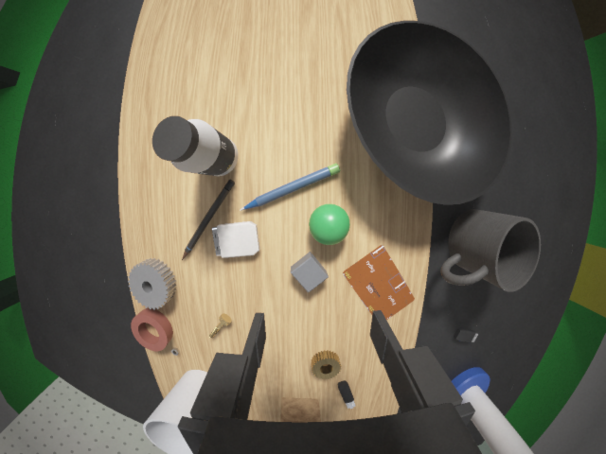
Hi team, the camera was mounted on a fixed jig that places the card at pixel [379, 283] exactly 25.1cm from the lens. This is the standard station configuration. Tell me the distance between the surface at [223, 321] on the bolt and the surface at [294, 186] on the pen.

Roughly 15cm.

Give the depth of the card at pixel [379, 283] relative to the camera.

25.1cm.

